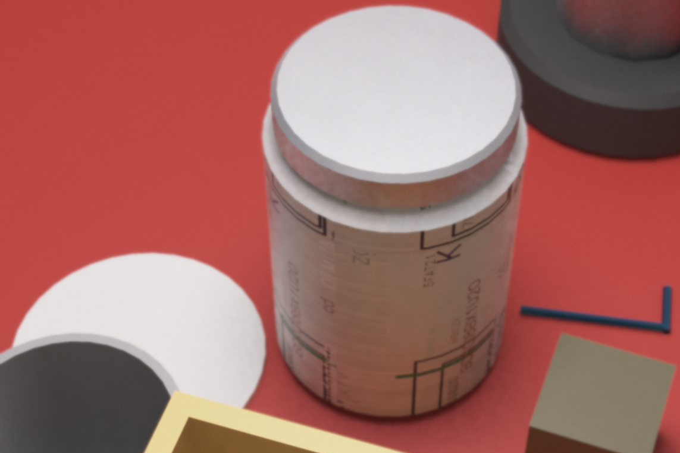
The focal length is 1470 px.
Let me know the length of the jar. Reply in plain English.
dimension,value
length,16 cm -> 16 cm, going by the figure you gave.
